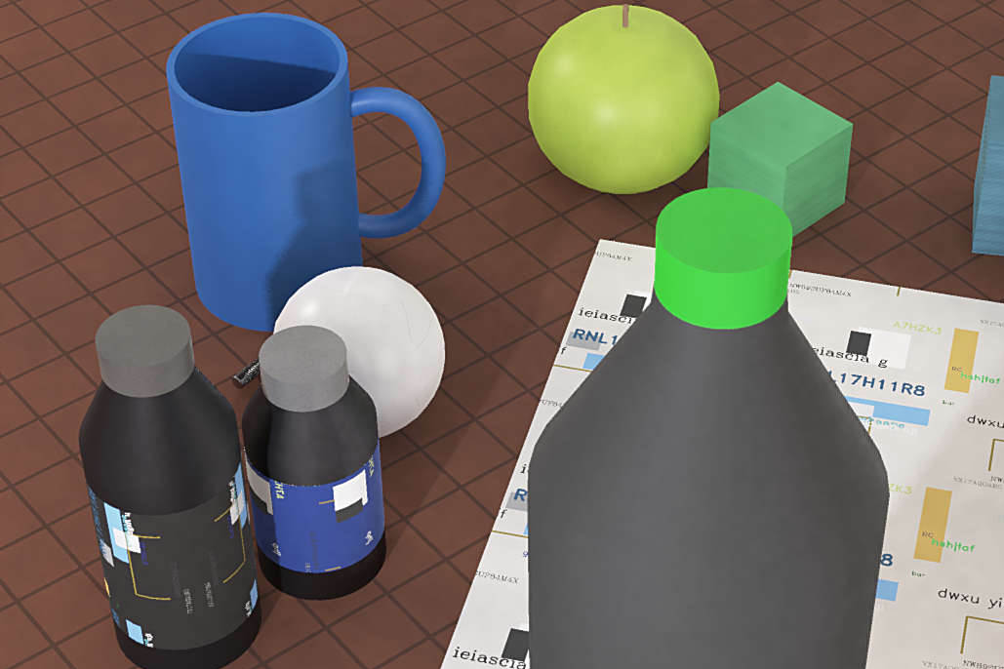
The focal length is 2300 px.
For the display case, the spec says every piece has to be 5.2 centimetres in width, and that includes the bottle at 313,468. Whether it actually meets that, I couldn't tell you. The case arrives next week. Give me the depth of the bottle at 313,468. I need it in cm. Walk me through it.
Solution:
Physical span ≈ 4.6 cm
Edge pixels: (247, 468), (379, 456)
Span in the image = √((379 − 247)² + (468 − 456)²) = 133 px
Depth = focal length × physical span ÷ span in the image = 2300 × 4.6 ÷ 133 = 79.5 cm
